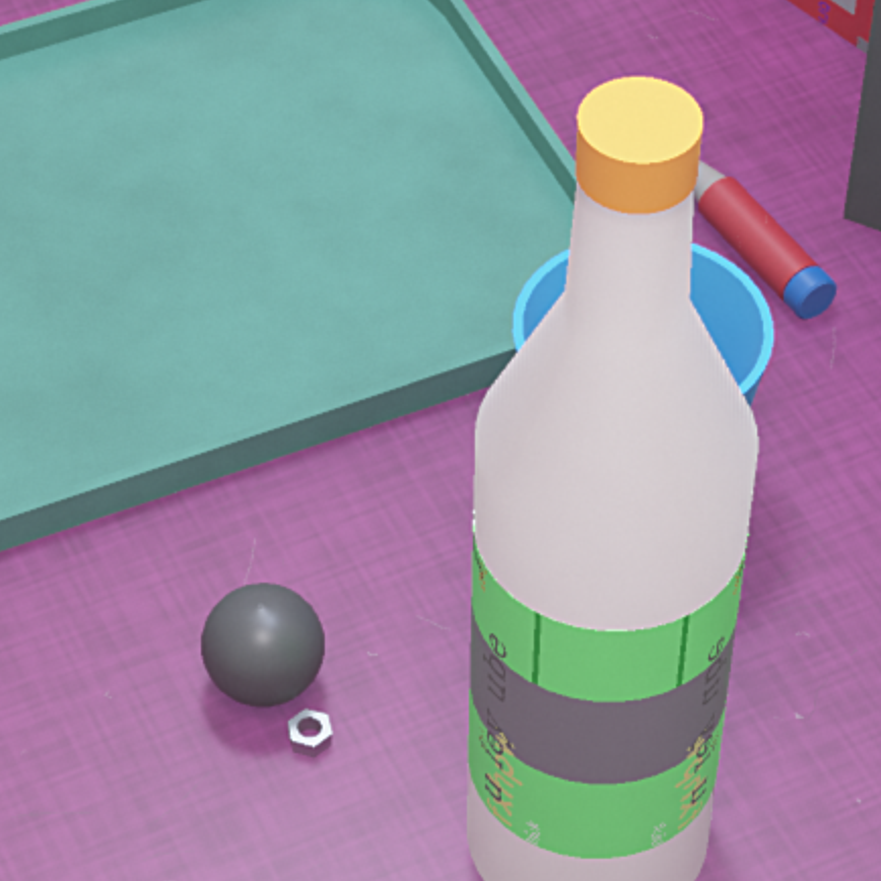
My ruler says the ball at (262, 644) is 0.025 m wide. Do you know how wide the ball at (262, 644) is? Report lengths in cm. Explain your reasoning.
Physical span = 2.5 cm (as stated)
There's nothing to calculate: the width is 2.5 cm.
